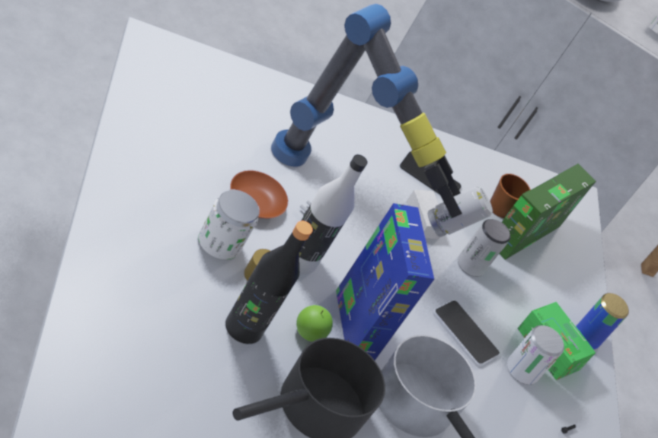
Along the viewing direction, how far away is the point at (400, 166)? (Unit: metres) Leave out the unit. 3.07
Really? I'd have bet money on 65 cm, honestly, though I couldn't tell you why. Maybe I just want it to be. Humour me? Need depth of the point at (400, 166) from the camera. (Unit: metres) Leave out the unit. 3.07
